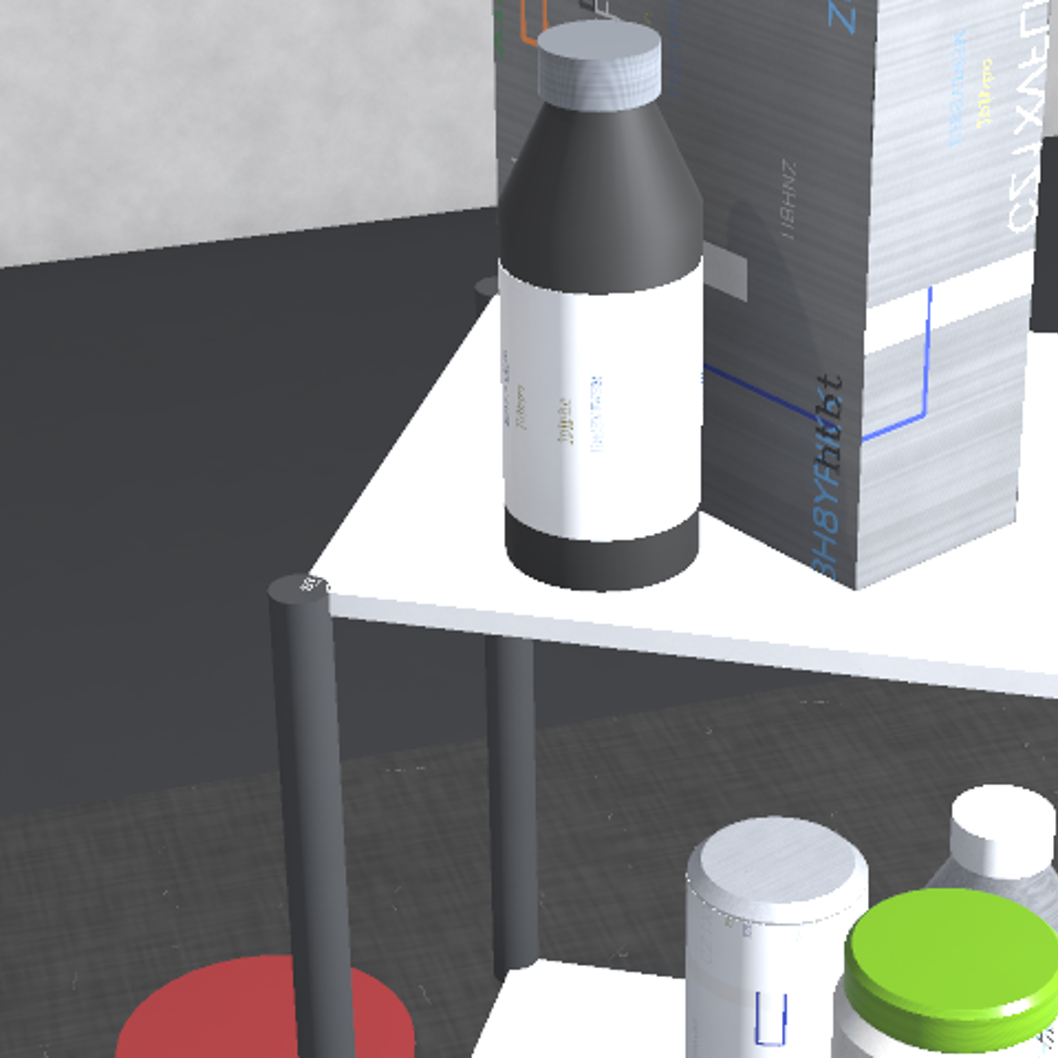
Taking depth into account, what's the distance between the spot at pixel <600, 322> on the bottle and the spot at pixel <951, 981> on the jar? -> 216mm
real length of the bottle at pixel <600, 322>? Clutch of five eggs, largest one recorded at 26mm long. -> 144mm
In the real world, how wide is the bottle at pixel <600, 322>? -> 50mm
